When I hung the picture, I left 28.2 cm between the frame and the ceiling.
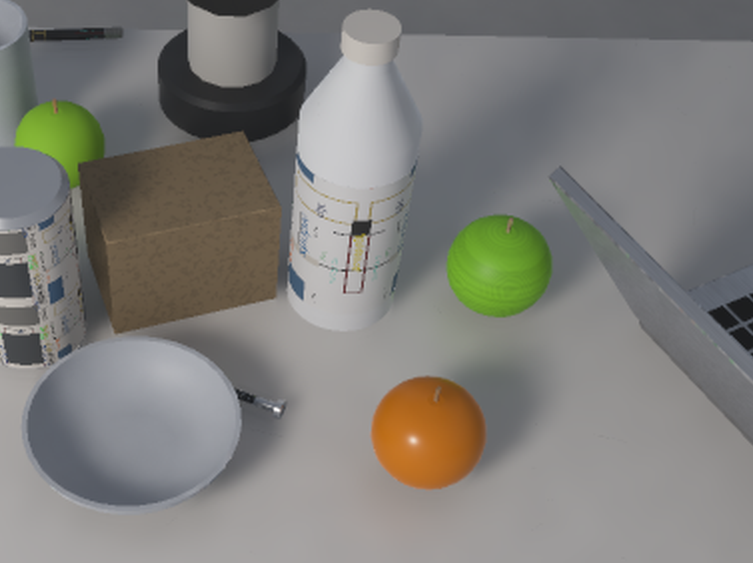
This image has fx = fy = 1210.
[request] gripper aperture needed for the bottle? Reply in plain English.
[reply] I'd say 6.5 cm.
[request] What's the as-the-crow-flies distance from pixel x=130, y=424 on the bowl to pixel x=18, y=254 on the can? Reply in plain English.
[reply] 11.8 cm or so.
